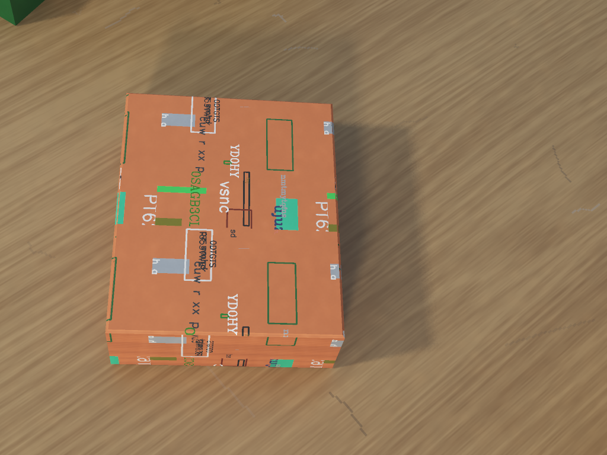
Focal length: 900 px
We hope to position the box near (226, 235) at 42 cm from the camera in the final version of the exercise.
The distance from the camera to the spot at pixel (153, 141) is 29.2 cm.
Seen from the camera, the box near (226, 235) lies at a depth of 27.8 cm.
